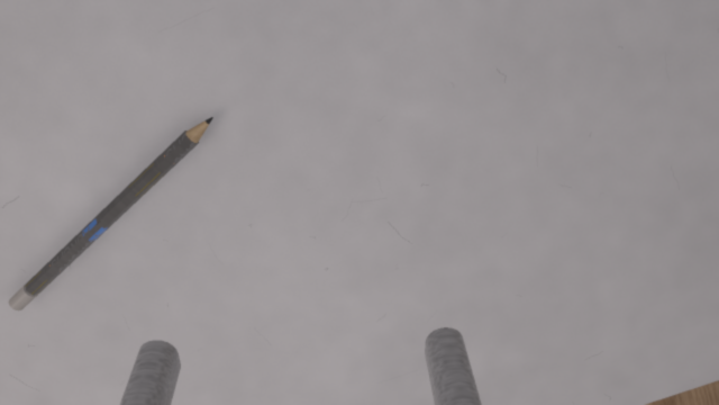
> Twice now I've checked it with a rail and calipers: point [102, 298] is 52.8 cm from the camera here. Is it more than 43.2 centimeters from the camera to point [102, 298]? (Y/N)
Y
